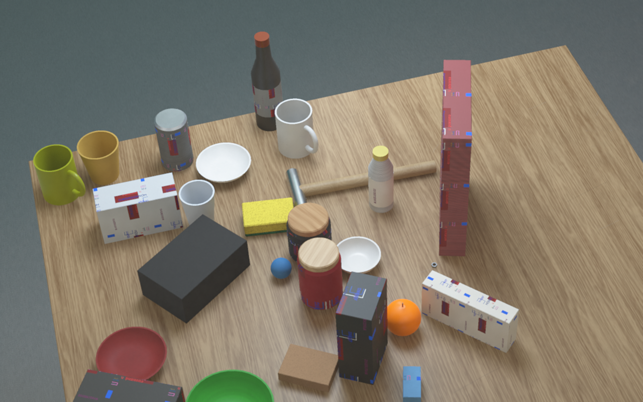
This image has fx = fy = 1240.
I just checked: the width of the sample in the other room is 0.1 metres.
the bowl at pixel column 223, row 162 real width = 0.11 metres
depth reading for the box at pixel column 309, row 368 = 2.16 metres
